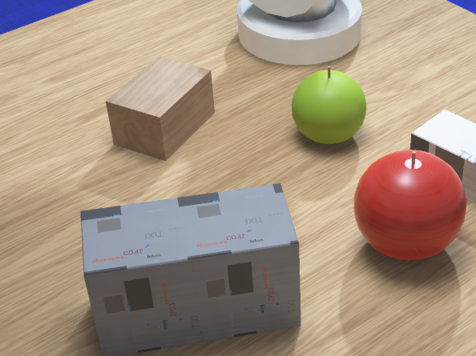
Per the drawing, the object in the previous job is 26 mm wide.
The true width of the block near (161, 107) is 69 mm.
